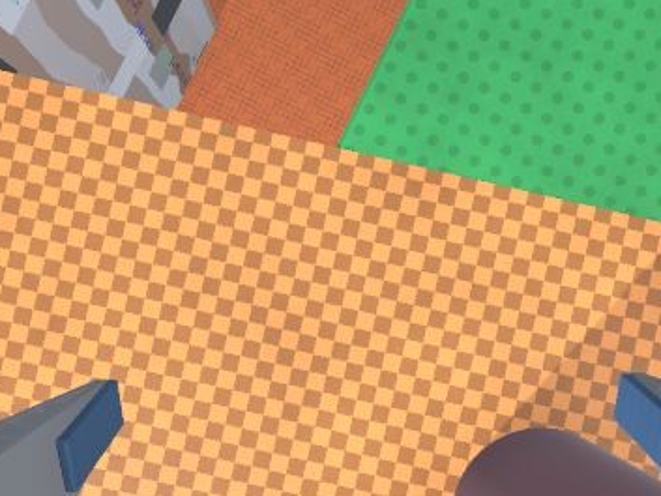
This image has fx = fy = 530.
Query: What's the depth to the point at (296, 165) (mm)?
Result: Maybe 256 millimetres.
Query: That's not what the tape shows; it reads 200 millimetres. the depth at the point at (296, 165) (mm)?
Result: It's 200 millimetres, as stated.
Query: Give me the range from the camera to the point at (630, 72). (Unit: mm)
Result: That's 205 millimetres.
